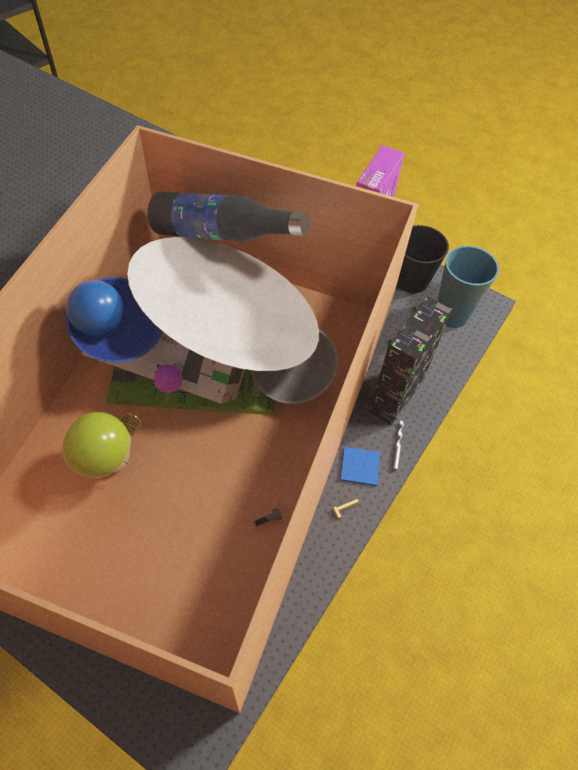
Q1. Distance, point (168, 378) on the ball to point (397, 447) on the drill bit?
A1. Approx. 32 cm.

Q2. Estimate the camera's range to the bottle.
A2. Approx. 83 cm.

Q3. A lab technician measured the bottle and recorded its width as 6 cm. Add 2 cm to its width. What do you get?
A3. 8 cm.

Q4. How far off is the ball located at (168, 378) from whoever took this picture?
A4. Approx. 82 cm.

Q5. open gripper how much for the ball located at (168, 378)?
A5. Approx. 4 cm.

